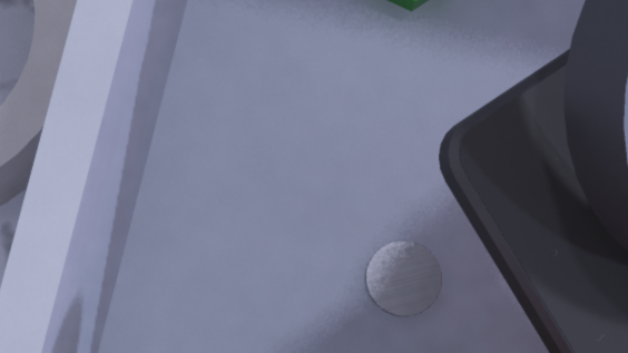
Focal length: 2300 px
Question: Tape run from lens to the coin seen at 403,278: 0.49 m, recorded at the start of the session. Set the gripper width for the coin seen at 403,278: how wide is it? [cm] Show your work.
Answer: Distance ≈ 49.0 cm (from the question)
Opposite edges: (365, 278), (441, 278)
Span in the image = 441 − 365 = 76 px
Physical span = distance × span in the image ÷ focal length = 49.0 × 76 ÷ 2300 = 1.6 cm
